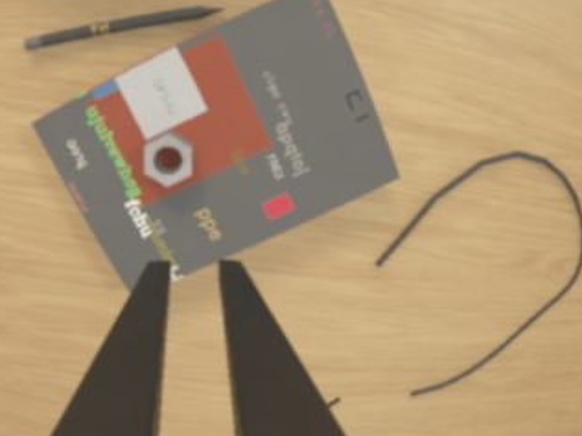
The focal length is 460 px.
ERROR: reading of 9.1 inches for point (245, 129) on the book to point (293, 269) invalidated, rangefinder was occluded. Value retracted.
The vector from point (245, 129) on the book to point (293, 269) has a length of 4.2 inches.
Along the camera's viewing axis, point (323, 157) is 10.6 inches out.
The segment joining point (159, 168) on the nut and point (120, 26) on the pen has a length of 3.4 inches.
